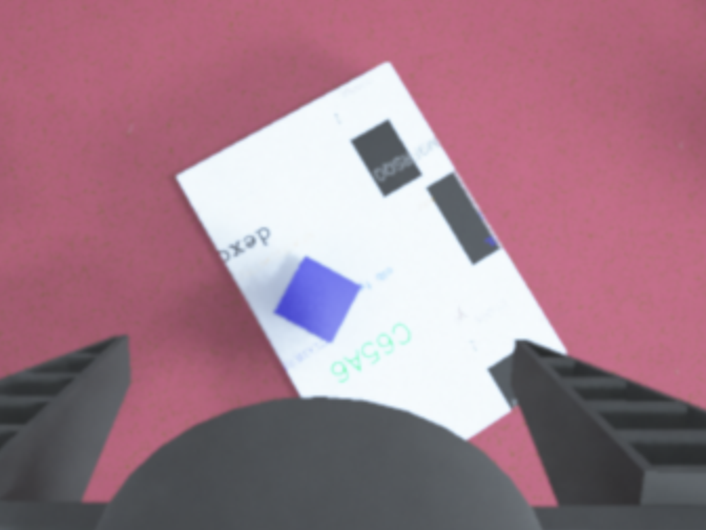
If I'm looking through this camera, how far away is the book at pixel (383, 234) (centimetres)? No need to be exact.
38
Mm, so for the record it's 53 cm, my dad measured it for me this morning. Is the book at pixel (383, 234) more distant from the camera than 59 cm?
No
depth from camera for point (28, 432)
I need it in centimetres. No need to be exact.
14
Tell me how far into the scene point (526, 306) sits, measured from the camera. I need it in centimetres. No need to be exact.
54
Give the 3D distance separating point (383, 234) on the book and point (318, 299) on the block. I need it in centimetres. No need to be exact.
9
